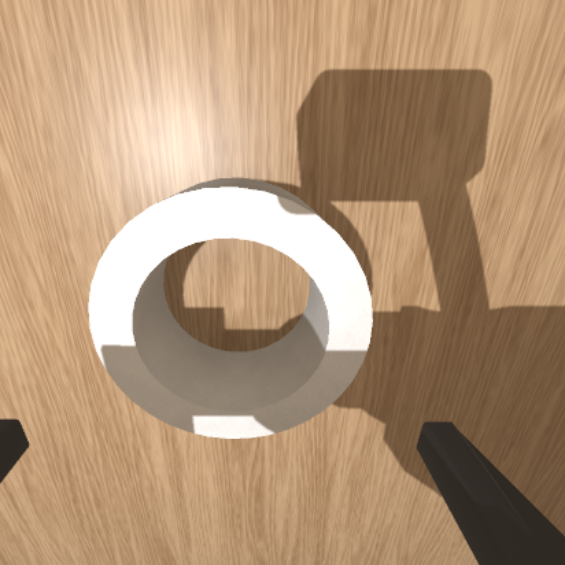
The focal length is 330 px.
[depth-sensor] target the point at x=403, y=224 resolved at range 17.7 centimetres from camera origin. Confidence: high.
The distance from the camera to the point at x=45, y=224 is 16 centimetres.
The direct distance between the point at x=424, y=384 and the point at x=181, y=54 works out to 22 centimetres.
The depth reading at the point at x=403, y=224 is 17.7 centimetres.
